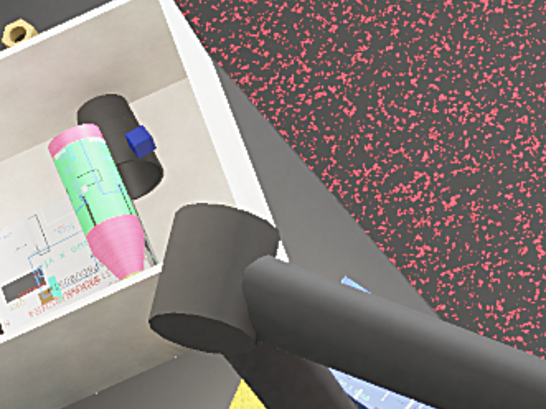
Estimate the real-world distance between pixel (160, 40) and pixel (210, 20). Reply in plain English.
Pixel (160, 40) and pixel (210, 20) are 123 cm apart.
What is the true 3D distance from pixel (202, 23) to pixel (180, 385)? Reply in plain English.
Taking depth into account, pixel (202, 23) and pixel (180, 385) are 138 cm apart.
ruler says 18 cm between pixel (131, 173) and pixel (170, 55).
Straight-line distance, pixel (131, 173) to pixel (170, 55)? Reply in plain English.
The straight-line distance between pixel (131, 173) and pixel (170, 55) is 18 cm.
